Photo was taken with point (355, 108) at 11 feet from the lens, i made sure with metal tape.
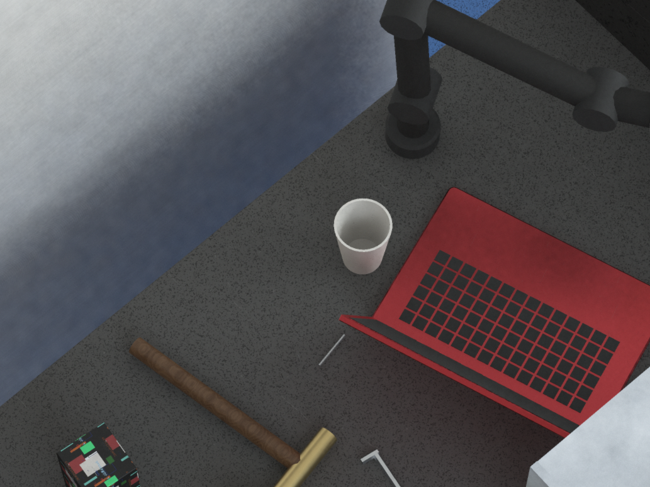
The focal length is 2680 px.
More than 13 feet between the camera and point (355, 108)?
No.

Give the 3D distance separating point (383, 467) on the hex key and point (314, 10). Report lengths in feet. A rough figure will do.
2 feet.

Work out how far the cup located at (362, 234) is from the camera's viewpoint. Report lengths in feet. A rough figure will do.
9 feet.

